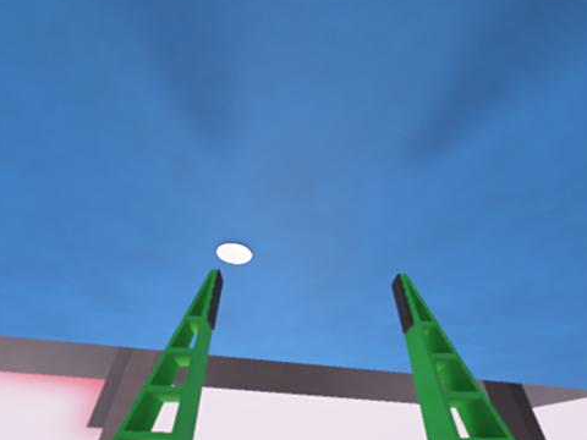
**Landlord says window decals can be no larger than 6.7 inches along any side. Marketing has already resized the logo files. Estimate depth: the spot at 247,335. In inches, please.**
12.7

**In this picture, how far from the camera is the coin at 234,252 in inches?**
7.7

